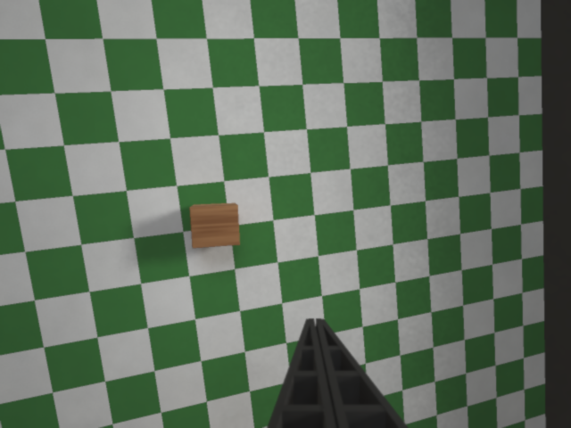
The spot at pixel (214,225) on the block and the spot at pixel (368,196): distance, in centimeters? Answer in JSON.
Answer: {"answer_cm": 15.6}
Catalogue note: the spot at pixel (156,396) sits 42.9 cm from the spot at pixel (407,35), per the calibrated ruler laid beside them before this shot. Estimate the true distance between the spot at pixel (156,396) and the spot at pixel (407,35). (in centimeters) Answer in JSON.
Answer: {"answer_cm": 42.9}
